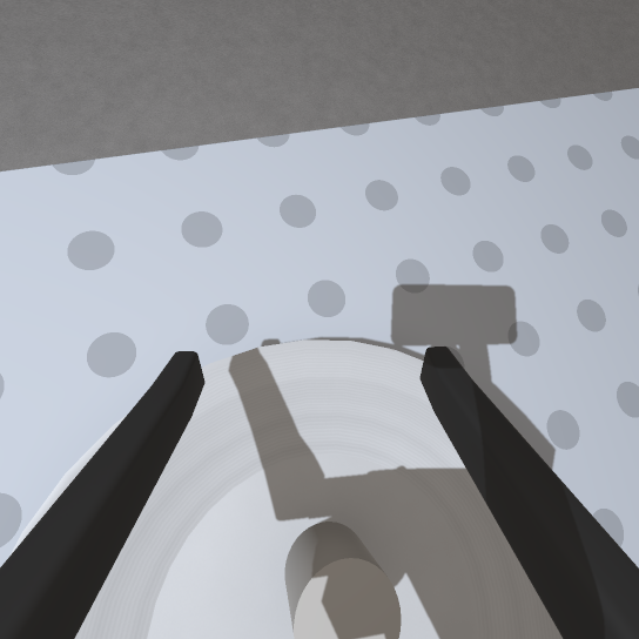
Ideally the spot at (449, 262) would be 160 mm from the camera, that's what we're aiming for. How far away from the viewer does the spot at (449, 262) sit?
about 213 mm
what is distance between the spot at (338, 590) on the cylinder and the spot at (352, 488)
about 48 mm
